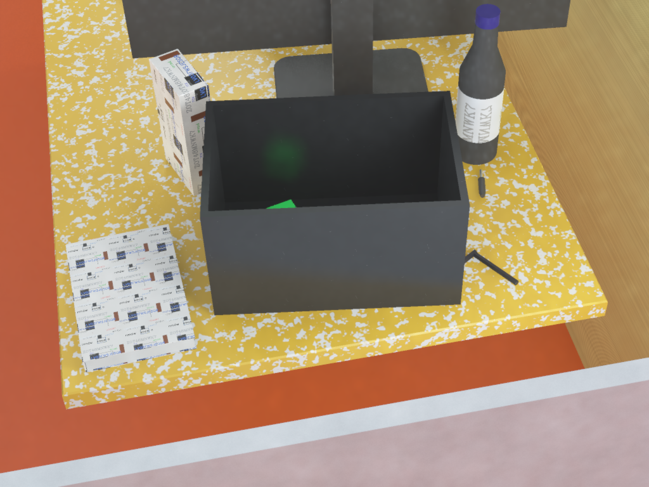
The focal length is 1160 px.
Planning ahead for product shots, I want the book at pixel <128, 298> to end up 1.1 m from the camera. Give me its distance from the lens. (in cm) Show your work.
Physical size ≈ 13.2 cm
Edge pixels: (75, 308), (182, 285)
Size in pixels = sqrt((182 - 75)^2 + (308 - 285)^2) = 109 px
Depth = focal length * physical size / size in pixels = 1160 * 13.2 / 109 = 140.5 cm
